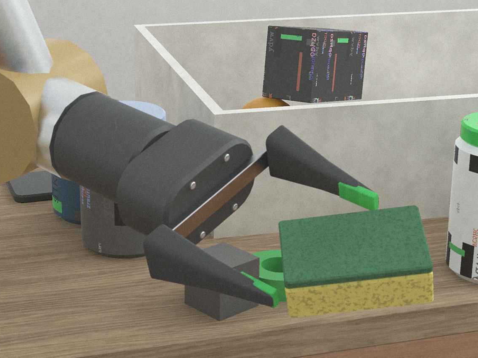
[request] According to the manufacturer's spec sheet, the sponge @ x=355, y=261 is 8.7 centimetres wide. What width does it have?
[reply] Width-wise, the sponge @ x=355, y=261 comes in at 8.7 centimetres.
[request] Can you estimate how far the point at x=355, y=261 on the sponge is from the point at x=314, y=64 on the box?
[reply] The Euclidean distance from the point at x=314, y=64 on the box to the point at x=355, y=261 on the sponge measures 54 centimetres.
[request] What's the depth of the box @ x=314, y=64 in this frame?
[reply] The range from the camera to the box @ x=314, y=64 is 117.2 centimetres.
